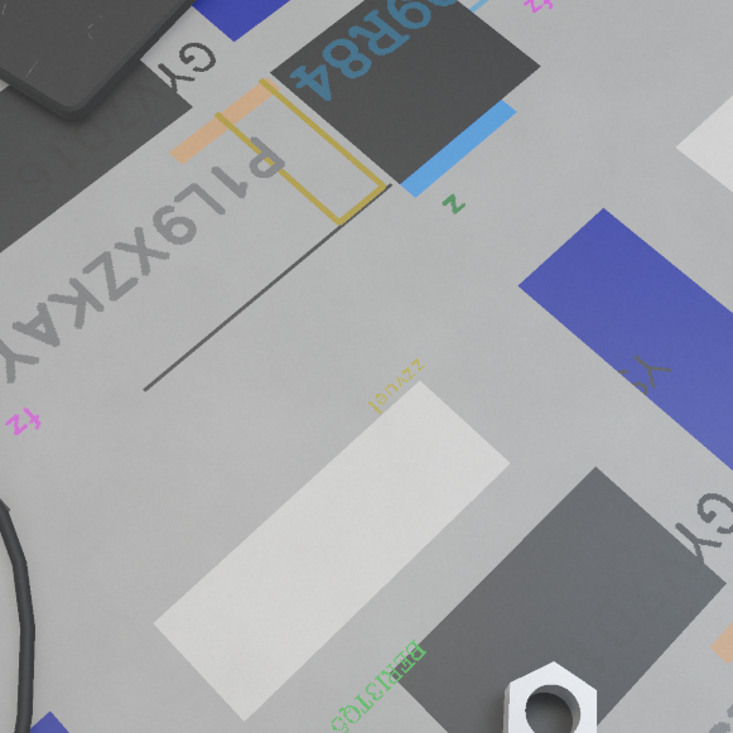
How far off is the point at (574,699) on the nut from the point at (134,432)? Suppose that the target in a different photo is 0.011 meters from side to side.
about 0.247 meters

